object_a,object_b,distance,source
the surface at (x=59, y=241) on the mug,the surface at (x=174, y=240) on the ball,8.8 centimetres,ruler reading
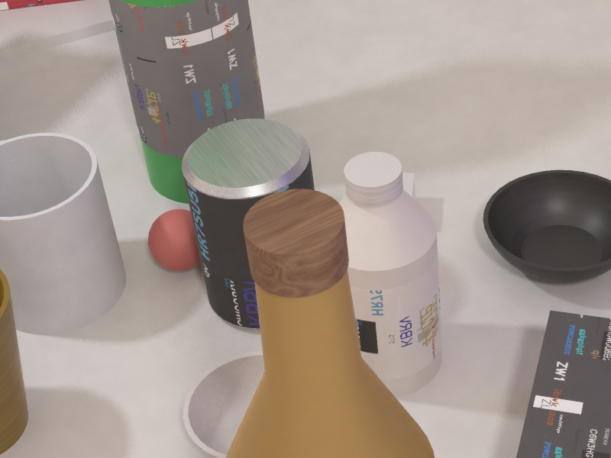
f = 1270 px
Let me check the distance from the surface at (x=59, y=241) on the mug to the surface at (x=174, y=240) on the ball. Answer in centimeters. Straight line: 8.8 centimetres.
